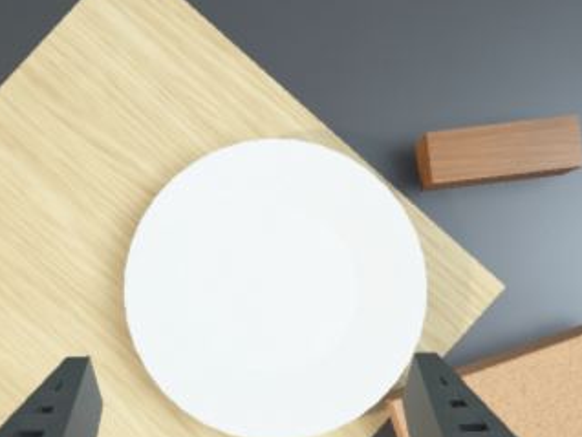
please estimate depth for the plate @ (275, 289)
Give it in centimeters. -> 34.9 centimeters
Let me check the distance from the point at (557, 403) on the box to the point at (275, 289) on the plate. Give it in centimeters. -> 17.1 centimeters
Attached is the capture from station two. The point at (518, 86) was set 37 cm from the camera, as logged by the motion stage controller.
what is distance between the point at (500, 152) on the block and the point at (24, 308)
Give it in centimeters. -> 29.2 centimeters
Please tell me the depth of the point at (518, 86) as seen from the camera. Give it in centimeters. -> 37 centimeters
